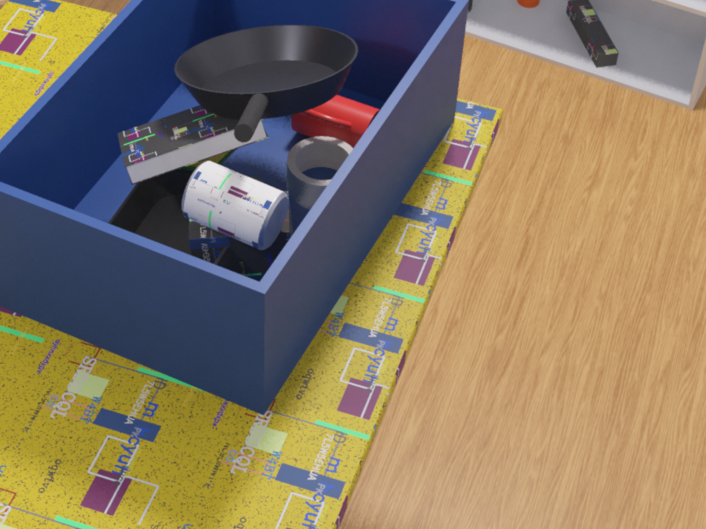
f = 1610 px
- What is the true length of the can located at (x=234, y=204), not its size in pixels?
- 0.12m
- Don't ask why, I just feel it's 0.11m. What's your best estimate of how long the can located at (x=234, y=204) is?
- 0.12m
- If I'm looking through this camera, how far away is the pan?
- 2.16m
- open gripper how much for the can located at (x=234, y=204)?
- 0.07m
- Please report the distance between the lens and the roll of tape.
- 2.23m
